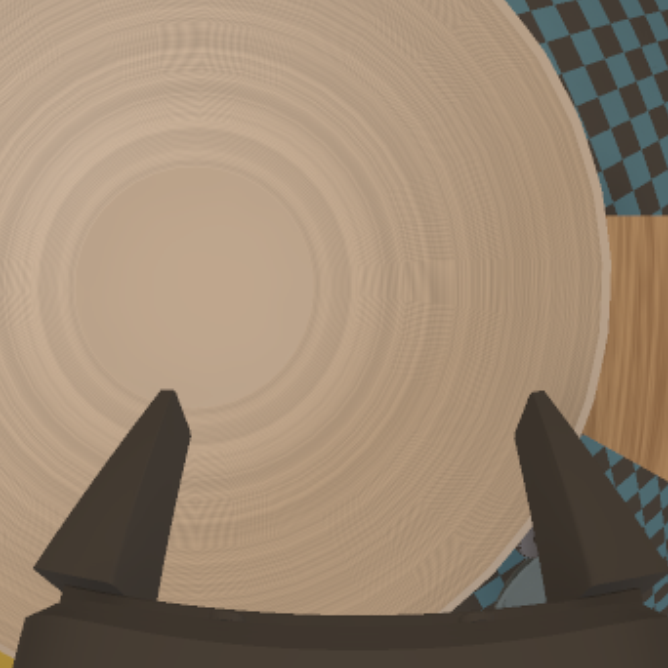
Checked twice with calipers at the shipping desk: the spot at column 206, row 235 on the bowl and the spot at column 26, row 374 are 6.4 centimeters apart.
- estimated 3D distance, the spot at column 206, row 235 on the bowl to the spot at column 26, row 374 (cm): 6.4
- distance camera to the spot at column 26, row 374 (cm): 11.9
